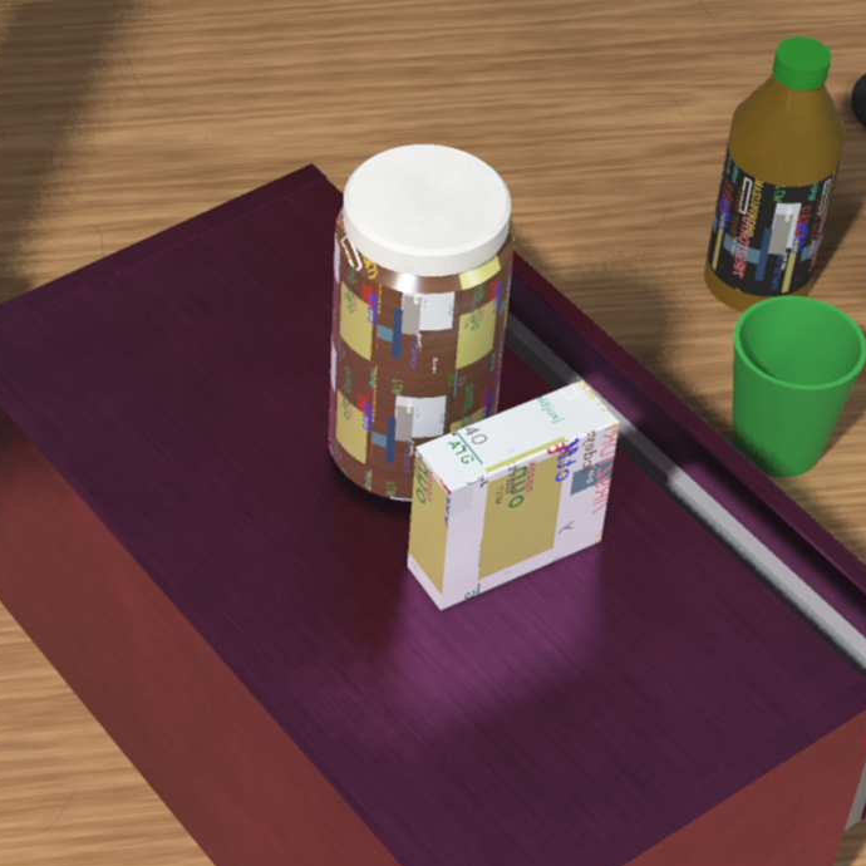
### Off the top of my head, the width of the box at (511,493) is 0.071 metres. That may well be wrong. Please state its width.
About 0.095 metres.

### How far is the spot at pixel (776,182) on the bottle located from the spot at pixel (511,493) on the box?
Around 0.408 metres.

